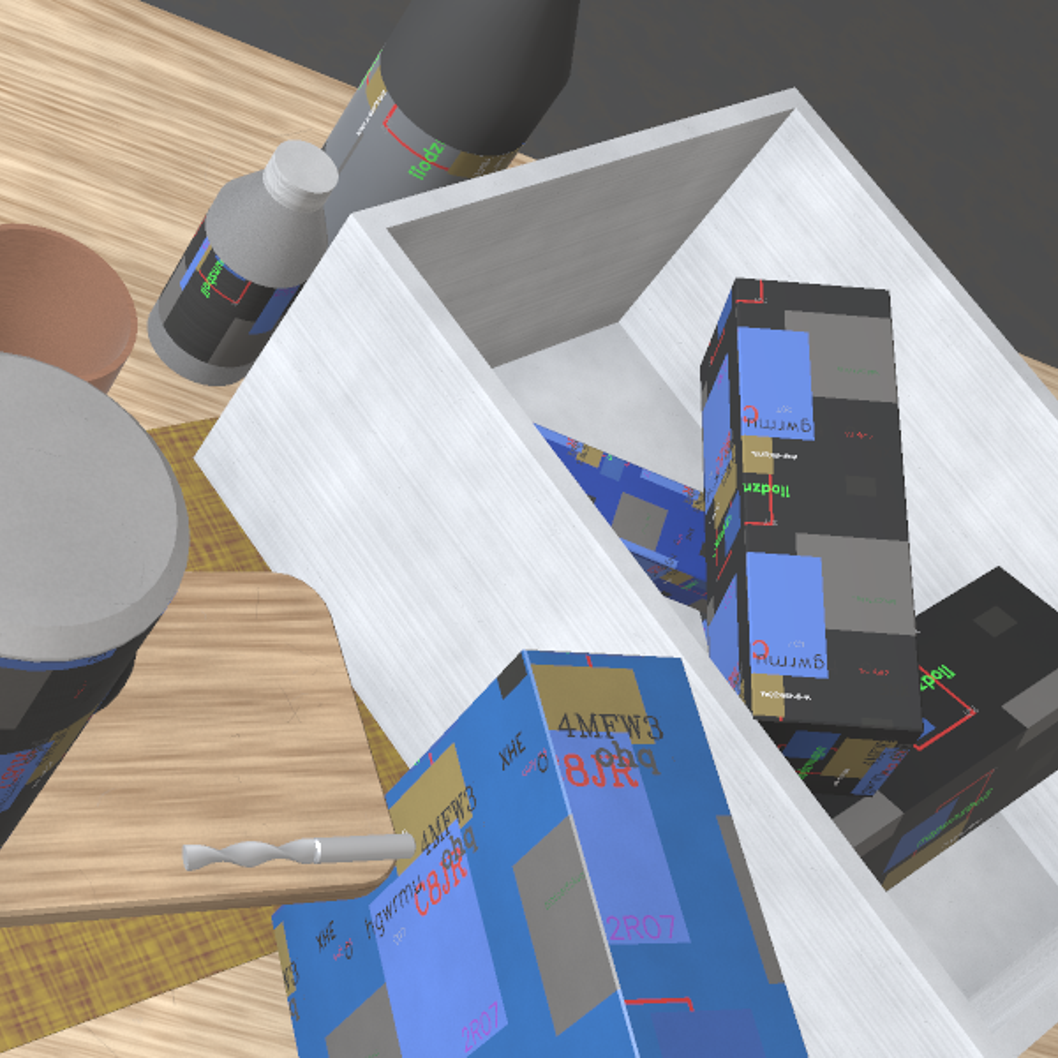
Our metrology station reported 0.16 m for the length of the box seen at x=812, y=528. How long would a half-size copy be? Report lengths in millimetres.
80 mm
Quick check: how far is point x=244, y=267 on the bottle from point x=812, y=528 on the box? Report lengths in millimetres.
214 mm
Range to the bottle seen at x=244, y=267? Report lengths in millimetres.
735 mm
